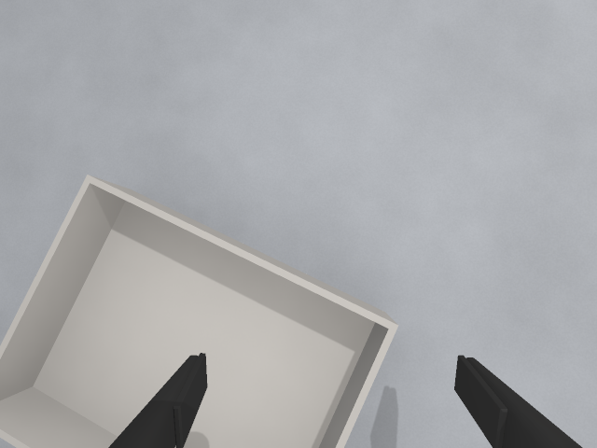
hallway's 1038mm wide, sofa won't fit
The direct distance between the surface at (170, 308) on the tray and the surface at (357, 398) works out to 88mm.
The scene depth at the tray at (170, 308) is 152mm.
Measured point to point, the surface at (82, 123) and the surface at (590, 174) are 232mm apart.
